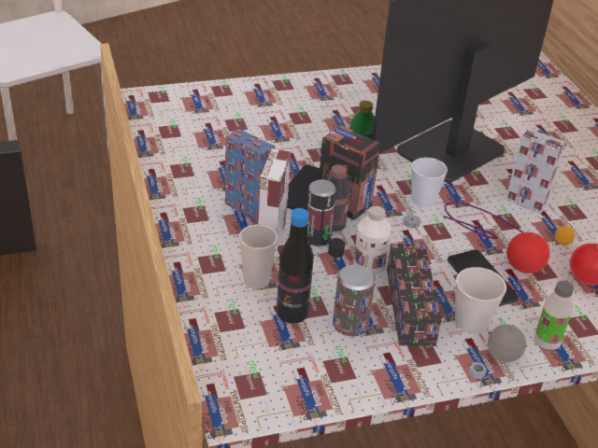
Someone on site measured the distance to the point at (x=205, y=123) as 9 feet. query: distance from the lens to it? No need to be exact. 9 feet
